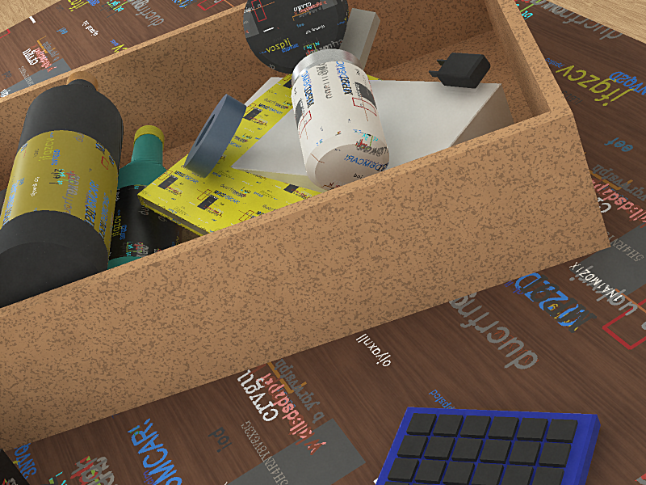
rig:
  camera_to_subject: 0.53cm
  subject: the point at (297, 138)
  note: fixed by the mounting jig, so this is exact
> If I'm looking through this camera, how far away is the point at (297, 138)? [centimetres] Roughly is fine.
It looks closer to 99cm, so I'd double-check that 0.53cm.
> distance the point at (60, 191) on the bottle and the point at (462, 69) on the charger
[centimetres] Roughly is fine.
33cm
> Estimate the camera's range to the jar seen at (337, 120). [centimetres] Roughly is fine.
85cm
